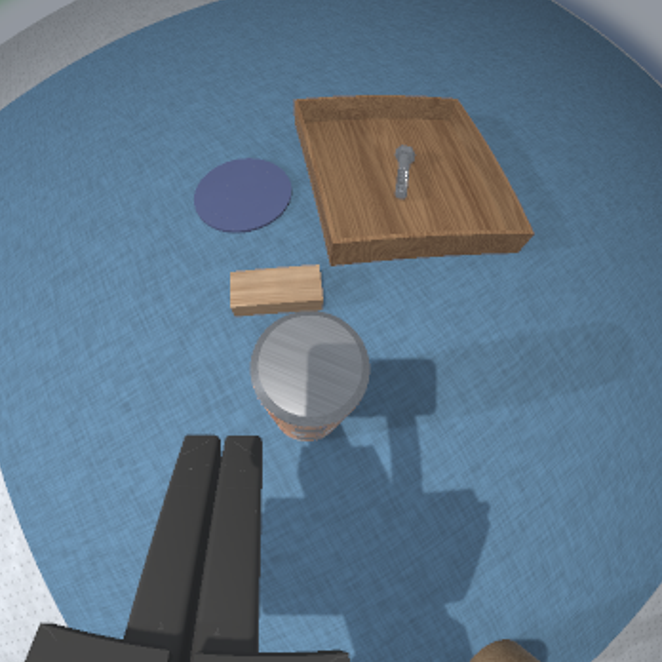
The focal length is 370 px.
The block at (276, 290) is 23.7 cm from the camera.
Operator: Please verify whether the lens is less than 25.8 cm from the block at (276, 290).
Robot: yes
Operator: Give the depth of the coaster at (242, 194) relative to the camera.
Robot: approximately 27.9 cm
